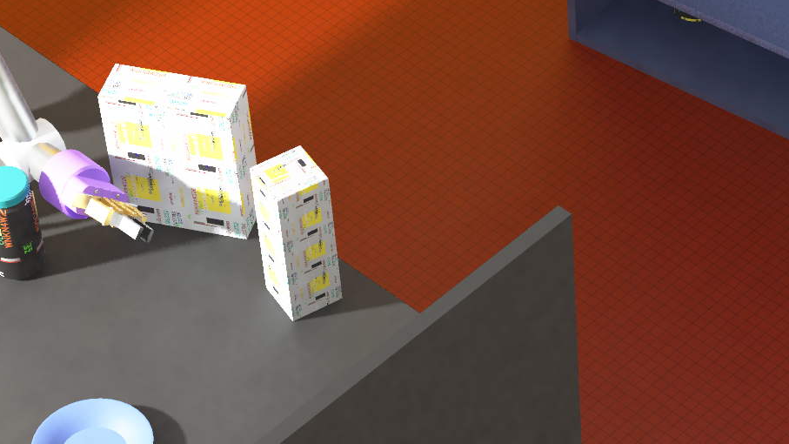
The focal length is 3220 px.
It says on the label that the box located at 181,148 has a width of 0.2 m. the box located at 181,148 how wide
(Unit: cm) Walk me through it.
True size ≈ 20.0 cm (your figure)
Answer: 20.0 cm
